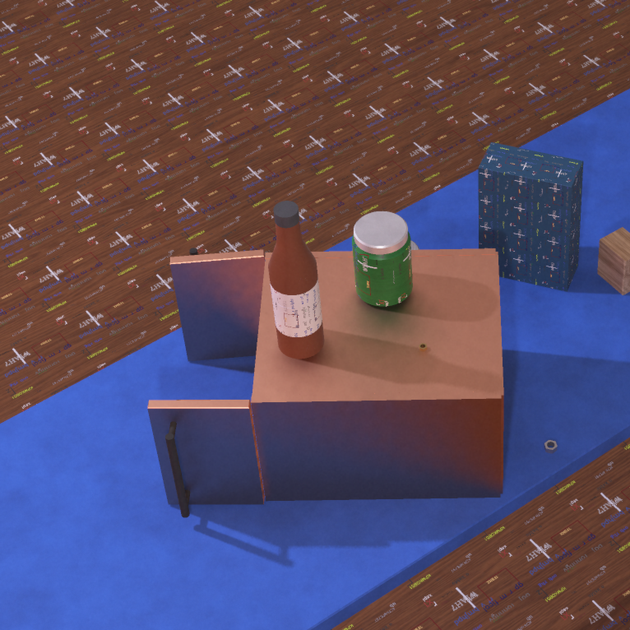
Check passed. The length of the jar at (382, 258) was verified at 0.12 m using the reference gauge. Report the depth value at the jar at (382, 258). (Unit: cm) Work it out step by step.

Physical size ≈ 12.0 cm (given)
Endpoints: (380, 211), (384, 306)
Apparent size = √((384 − 380)² + (306 − 211)²) = 95 px
Focal length ≈ 1710 px
Distance from the camera = focal length × physical size ÷ apparent size = 1710 × 12.0 ÷ 95 = 216.0 cm
